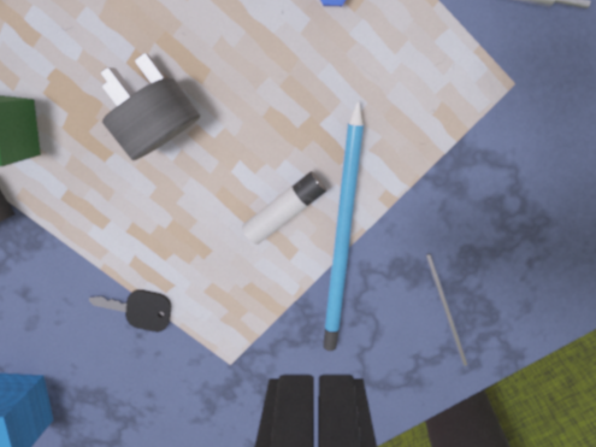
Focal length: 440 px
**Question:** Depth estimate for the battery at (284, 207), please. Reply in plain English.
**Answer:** About 23.9 cm.

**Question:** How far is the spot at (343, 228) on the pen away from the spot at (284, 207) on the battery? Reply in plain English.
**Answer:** My estimate is 3.5 cm.

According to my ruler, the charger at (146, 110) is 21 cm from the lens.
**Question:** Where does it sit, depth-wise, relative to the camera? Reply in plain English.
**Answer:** That's given as 21 cm.

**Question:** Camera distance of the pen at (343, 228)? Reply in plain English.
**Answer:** 24.9 cm from the camera.

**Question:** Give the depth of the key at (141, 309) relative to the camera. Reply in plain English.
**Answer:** 28.4 cm.

